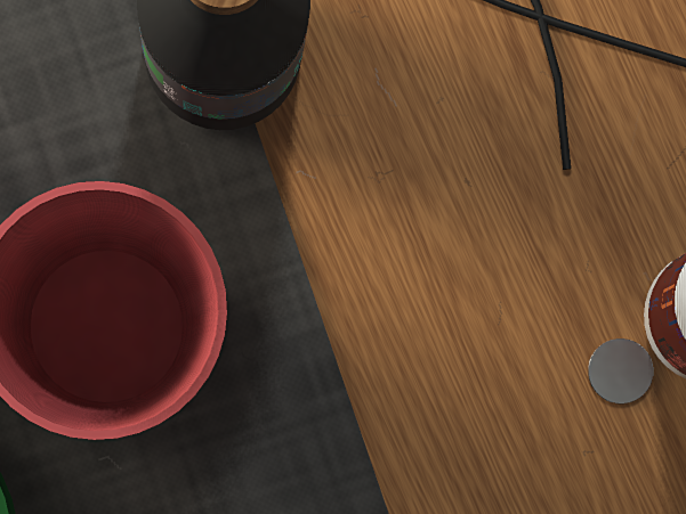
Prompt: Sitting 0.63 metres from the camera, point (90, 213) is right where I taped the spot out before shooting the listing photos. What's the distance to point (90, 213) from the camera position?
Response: 0.63 metres.

